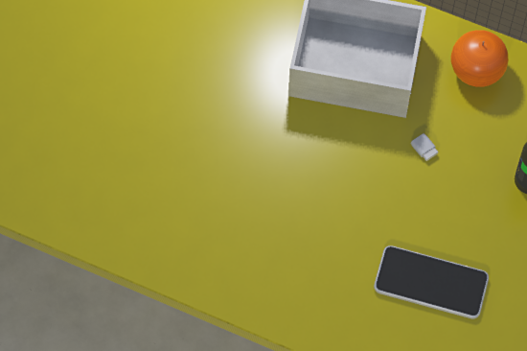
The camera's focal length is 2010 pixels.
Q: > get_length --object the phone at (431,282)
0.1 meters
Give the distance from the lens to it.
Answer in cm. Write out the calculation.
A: Physical size ≈ 10.0 cm (given)
Endpoints: (379, 267), (483, 296)
Apparent size = √((483 − 379)² + (296 − 267)²) = 108 px
Distance from the camera = focal length × physical size / apparent size = 2010 × 10.0 / 108 = 186.1 cm
